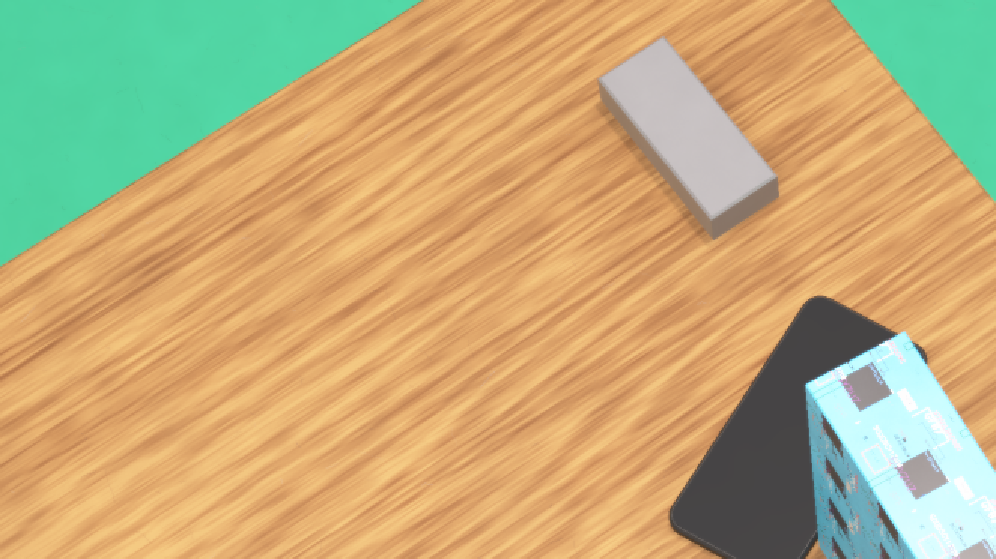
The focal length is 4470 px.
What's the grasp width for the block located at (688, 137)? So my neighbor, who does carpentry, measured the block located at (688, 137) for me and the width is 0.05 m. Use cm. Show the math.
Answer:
Actual span = 5.0 cm (as stated)
There's nothing to calculate: the width is 5.0 cm.
